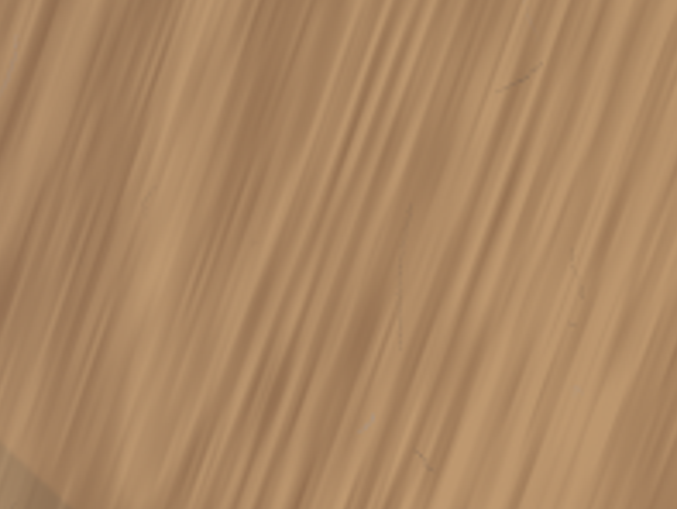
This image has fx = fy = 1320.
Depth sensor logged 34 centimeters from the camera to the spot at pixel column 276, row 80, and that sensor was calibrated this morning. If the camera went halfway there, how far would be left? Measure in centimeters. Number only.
17

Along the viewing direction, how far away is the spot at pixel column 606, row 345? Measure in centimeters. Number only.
35.9

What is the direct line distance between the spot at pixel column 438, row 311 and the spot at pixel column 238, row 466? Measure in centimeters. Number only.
6.5

